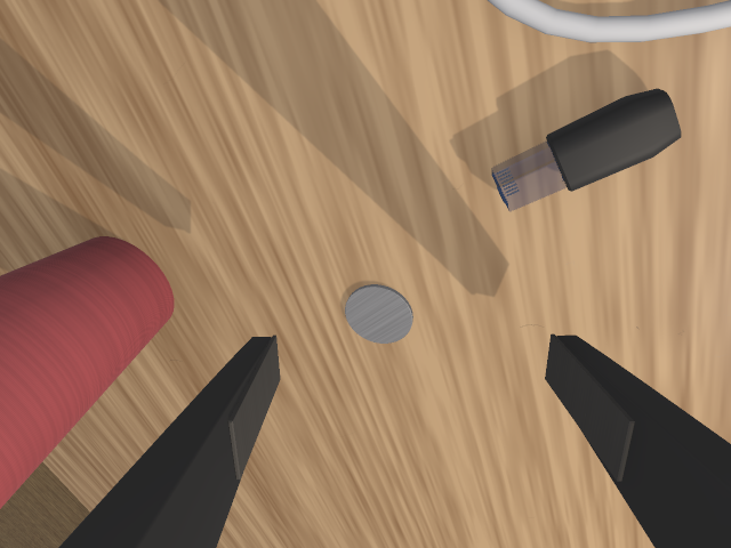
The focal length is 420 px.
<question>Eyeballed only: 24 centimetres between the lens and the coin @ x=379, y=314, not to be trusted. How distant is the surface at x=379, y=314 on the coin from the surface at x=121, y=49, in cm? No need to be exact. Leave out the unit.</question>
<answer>12</answer>
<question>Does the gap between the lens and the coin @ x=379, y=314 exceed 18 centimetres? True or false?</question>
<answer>false</answer>
